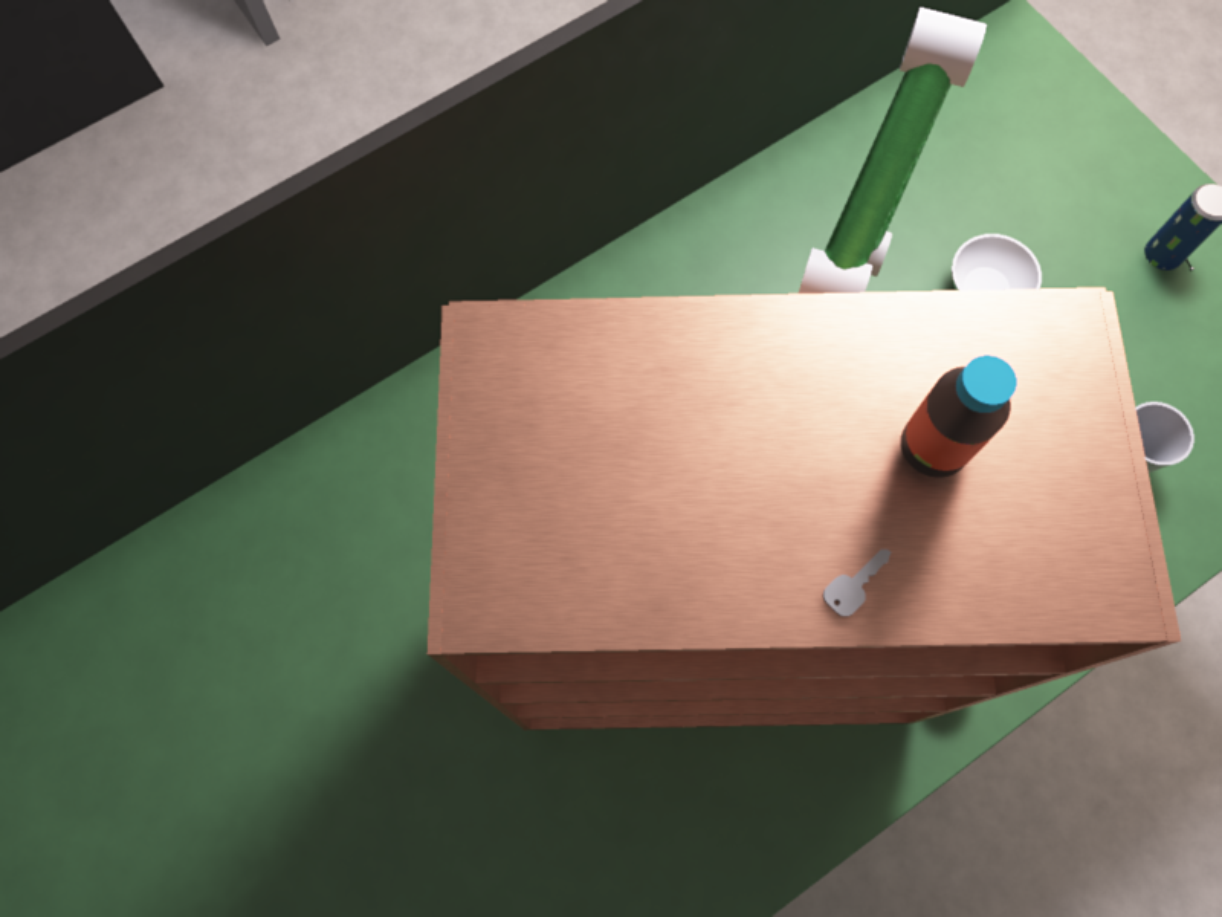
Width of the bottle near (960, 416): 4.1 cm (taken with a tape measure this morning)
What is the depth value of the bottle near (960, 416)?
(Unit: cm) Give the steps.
Physical span ≈ 4.1 cm (given)
Opposite edges: (931, 386), (987, 442)
Span in pixels = √((987 - 931)² + (442 - 386)²) = 79 px
Focal length ≈ 1020 px
Distance = focal length × physical span / span in pixels = 1020 × 4.1 / 79 = 52.9 cm
